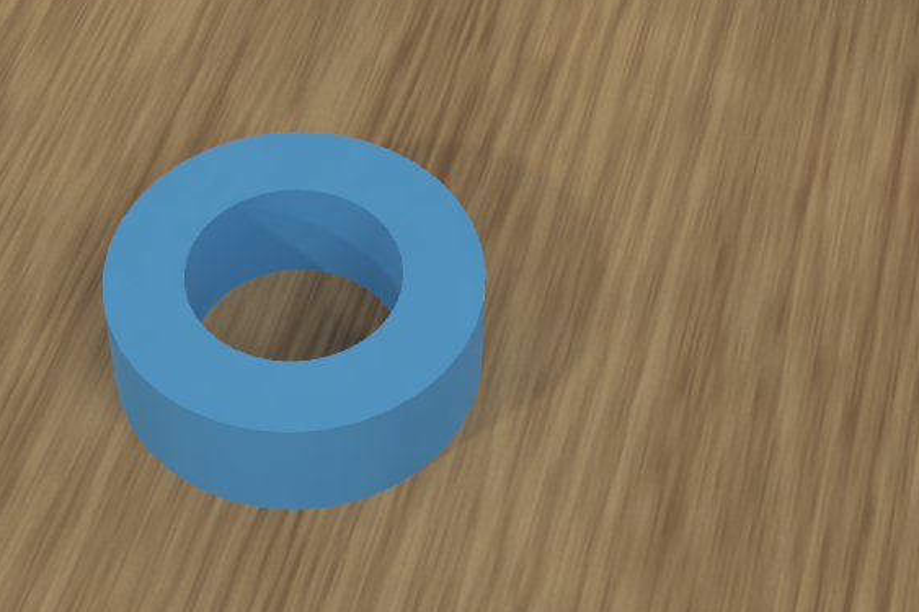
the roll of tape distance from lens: 29.5cm.
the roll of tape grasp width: 5.4cm.
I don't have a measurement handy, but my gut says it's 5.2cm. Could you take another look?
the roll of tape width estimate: 5.4cm.
